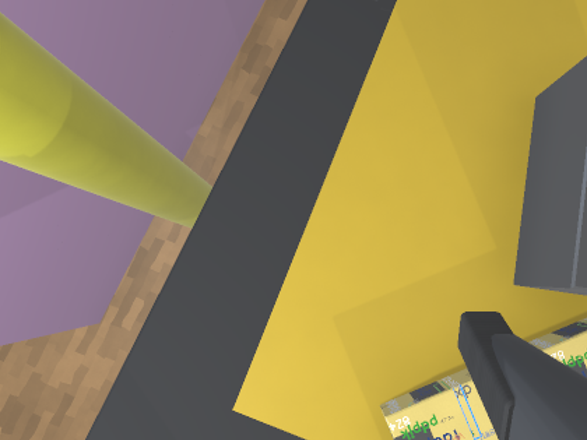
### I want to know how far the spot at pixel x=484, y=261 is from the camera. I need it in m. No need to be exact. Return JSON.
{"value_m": 0.31}

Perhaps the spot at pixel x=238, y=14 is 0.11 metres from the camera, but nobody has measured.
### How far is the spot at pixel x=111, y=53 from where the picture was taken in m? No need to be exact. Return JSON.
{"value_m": 0.77}

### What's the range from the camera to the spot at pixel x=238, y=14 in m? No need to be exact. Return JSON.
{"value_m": 1.16}

